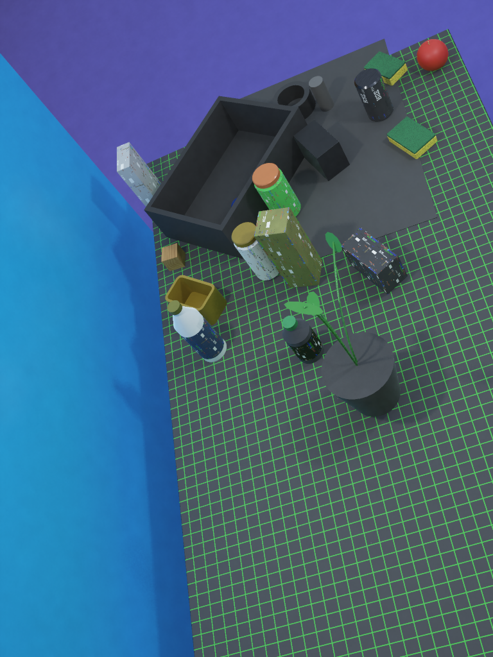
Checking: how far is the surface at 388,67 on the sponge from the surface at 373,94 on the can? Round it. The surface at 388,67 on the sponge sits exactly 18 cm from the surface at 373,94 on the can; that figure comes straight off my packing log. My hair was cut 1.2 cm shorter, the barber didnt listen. 18 cm
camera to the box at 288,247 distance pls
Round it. Around 196 cm
